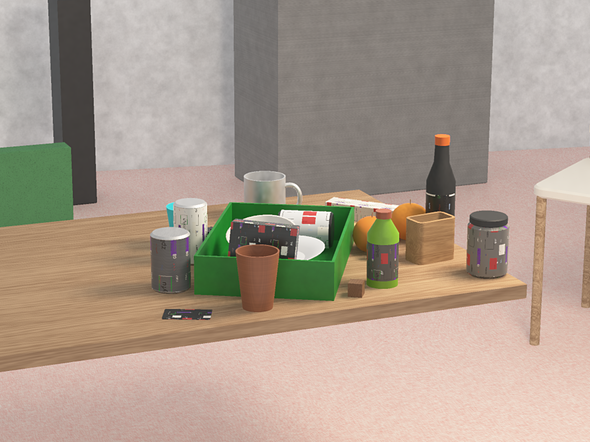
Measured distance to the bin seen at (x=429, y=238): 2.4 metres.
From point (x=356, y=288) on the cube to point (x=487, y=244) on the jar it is 0.22 metres.
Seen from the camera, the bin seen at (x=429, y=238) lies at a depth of 2.4 metres.
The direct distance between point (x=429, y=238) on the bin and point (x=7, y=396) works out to 1.14 metres.
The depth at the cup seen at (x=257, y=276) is 2.17 metres.
